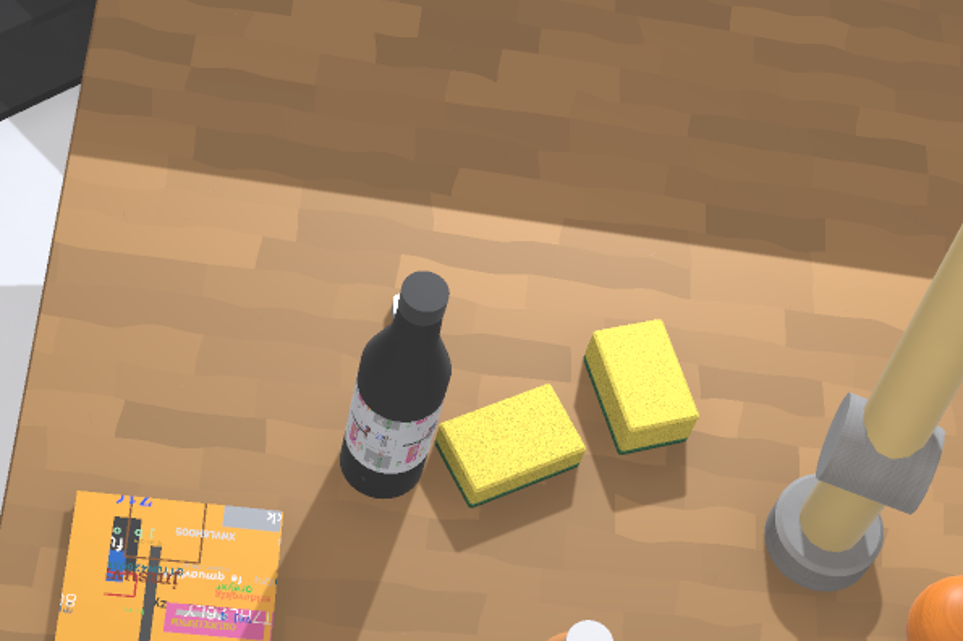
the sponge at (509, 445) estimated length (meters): 0.1
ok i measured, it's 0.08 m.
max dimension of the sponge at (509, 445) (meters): 0.08
